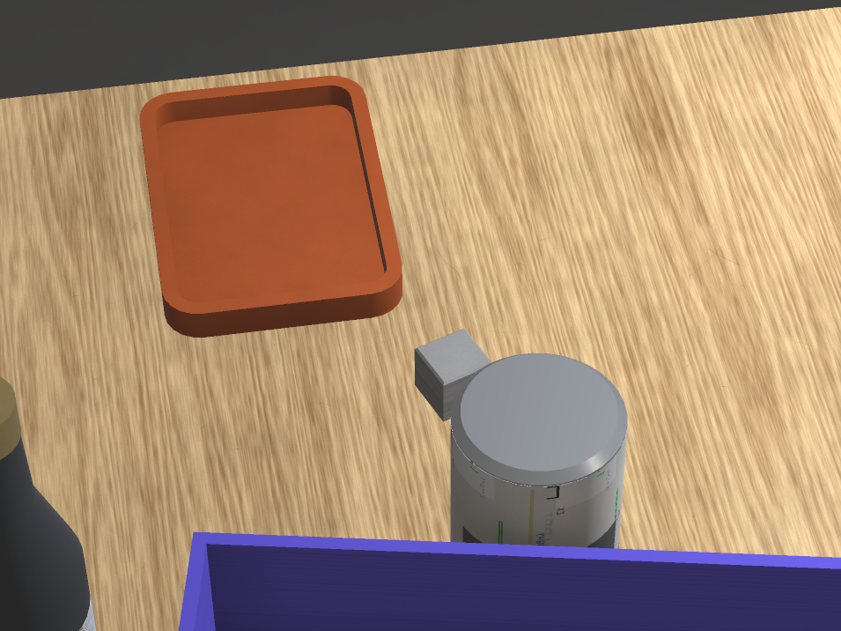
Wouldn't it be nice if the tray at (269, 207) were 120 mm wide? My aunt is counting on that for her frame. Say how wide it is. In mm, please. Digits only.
116

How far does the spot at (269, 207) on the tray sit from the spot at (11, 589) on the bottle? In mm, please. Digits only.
400

